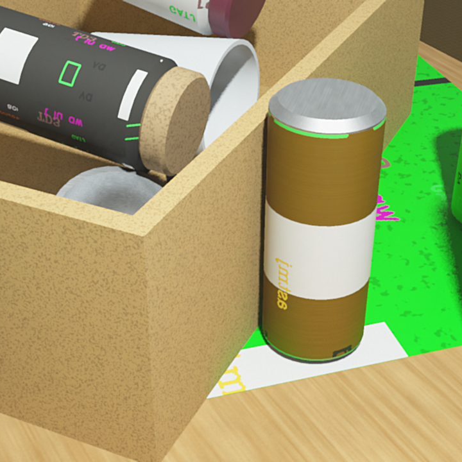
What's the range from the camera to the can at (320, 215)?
41.5 centimeters

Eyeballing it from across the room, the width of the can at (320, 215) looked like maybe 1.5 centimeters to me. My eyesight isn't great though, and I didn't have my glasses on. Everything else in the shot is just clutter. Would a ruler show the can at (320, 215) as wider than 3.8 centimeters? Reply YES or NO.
YES

